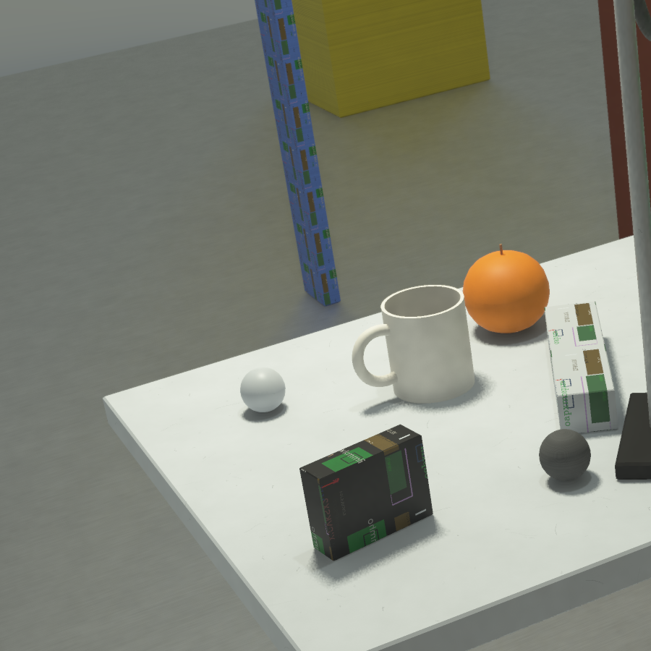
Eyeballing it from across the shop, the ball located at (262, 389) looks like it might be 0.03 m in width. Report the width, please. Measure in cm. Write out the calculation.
Distance from the camera ~ 142.4 cm
Endpoints: (240, 389), (285, 389)
Size in pixels = 285 - 240 = 45 px
Focal length ~ 1630 px
Real size = distance from the camera * size in pixels / focal length = 142.4 * 45 / 1630 = 3.9 cm
